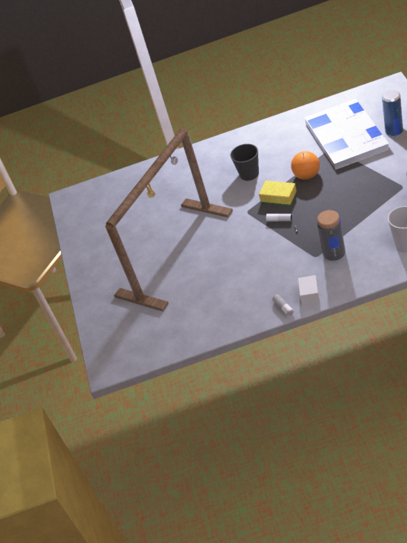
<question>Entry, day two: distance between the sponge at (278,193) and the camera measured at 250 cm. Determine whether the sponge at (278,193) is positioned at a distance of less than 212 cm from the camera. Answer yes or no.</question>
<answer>No</answer>
